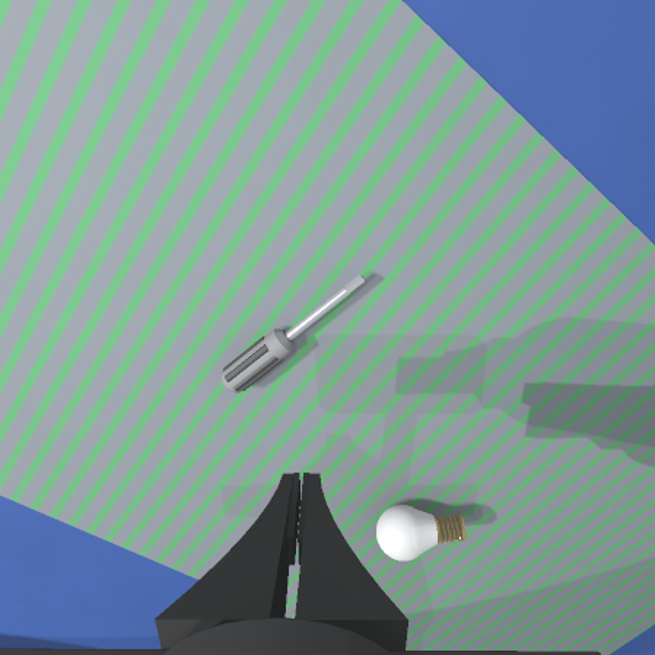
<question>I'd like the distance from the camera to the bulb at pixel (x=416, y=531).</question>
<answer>Close to 28 centimetres.</answer>
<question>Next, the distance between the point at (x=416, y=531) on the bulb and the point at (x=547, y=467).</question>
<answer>9.2 centimetres or so.</answer>
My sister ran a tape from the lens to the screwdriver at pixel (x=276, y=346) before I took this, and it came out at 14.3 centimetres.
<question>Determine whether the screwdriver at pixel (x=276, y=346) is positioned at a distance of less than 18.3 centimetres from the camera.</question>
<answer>Yes.</answer>
